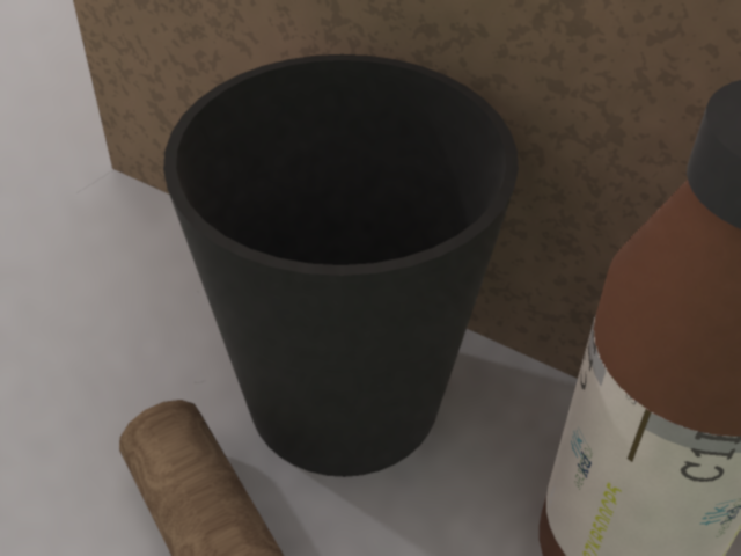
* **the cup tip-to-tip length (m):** 0.11
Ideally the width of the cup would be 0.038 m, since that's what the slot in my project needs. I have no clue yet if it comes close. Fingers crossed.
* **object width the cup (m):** 0.078
